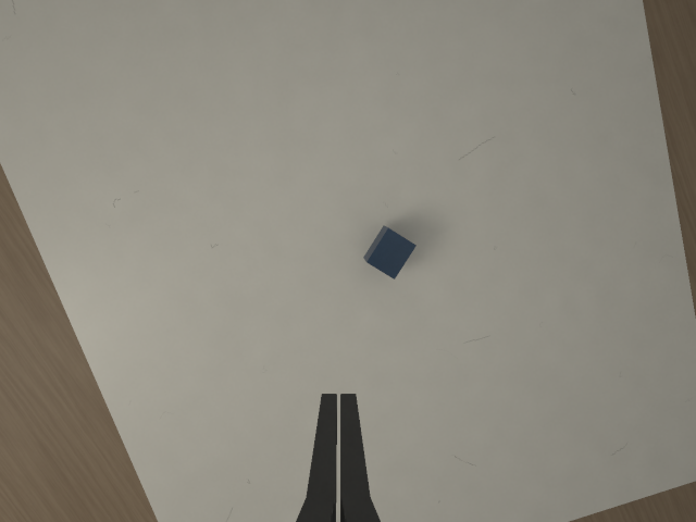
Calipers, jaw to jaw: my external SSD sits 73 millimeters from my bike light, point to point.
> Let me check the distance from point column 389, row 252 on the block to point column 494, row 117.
119 millimeters
